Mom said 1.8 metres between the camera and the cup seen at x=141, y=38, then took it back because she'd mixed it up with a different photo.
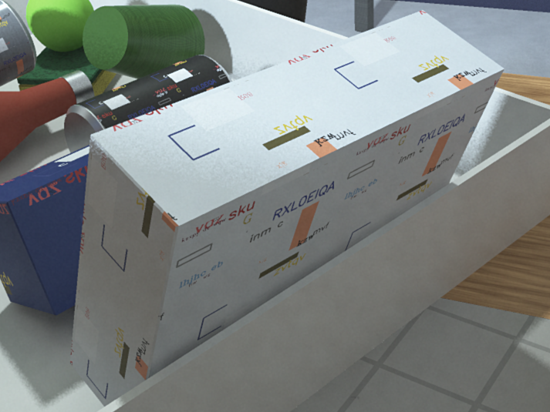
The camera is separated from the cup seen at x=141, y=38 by 0.712 metres.
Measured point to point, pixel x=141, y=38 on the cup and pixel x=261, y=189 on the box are 0.402 metres apart.
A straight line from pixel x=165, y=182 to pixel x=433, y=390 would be 0.213 metres long.
